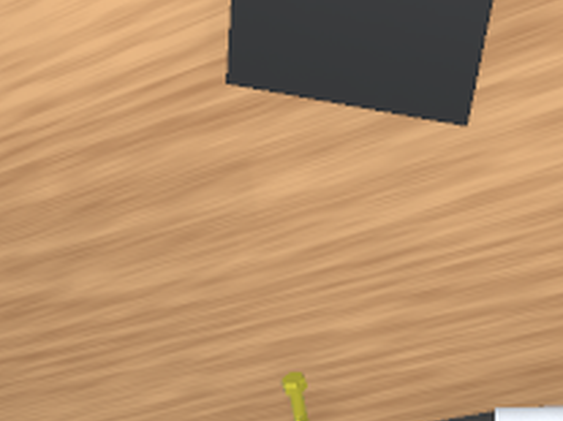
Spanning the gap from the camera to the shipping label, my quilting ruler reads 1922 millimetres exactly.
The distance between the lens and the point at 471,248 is 300 millimetres.
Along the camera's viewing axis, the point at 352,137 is 293 millimetres out.
